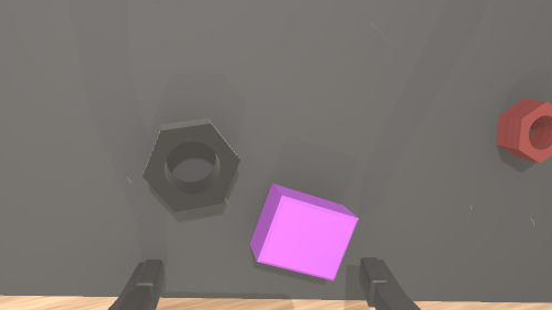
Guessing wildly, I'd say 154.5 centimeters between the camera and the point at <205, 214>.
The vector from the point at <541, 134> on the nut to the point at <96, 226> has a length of 21.3 centimeters.
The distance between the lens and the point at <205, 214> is 17.1 centimeters.
